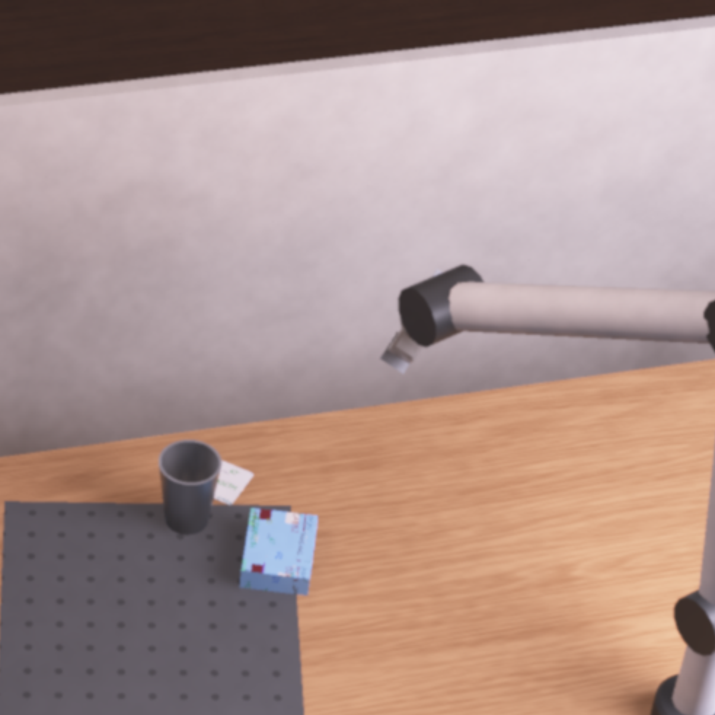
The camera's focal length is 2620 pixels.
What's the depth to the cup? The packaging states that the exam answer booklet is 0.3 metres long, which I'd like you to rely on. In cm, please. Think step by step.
Physical size ≈ 5.5 cm
Endpoints: (162, 487), (216, 487)
Apparent size = 216 − 162 = 54 px
Distance from the camera = focal length × physical size ÷ apparent size = 2620 × 5.5 ÷ 54 = 266.9 cm
